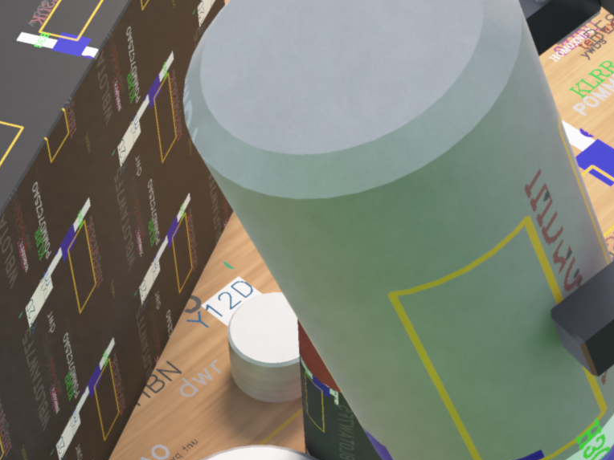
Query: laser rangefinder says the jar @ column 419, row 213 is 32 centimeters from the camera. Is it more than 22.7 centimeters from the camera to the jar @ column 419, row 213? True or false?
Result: True
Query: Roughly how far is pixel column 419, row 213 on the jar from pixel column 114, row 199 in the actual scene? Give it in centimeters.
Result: Straight line: 33.9 centimeters.
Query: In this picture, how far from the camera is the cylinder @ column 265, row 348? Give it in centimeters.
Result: 70.7 centimeters from the camera.
